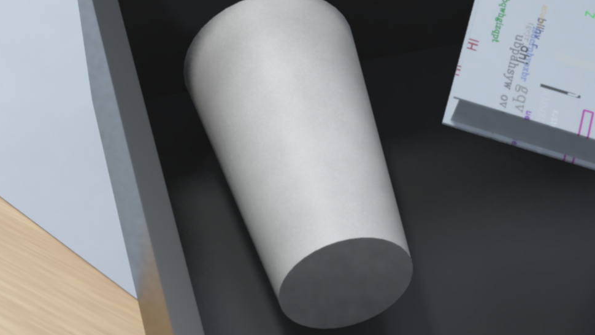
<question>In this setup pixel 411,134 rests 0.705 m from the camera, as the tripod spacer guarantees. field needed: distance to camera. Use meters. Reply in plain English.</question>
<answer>Seen from the camera, pixel 411,134 lies at a depth of 0.705 m.</answer>
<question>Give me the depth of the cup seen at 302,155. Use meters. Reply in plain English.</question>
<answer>The cup seen at 302,155 sits 0.605 m from the camera.</answer>
